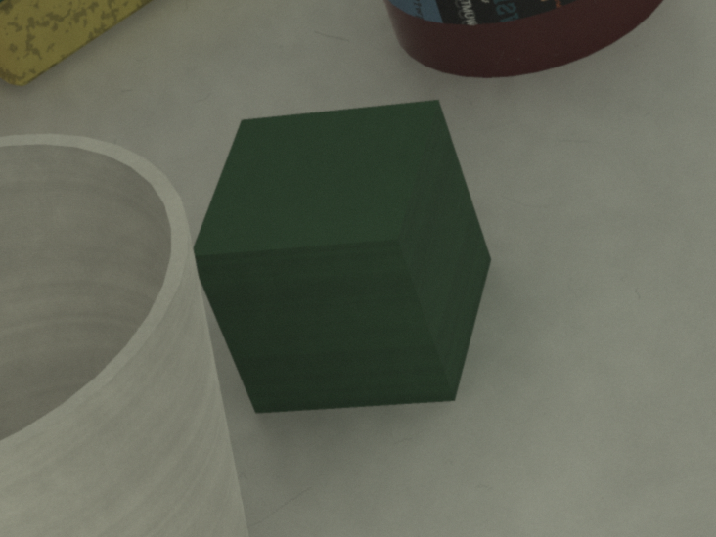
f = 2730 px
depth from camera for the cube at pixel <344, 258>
51.4 centimeters

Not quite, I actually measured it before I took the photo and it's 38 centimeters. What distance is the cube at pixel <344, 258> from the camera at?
38 centimeters

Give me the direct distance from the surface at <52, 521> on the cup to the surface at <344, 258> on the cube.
7.1 centimeters

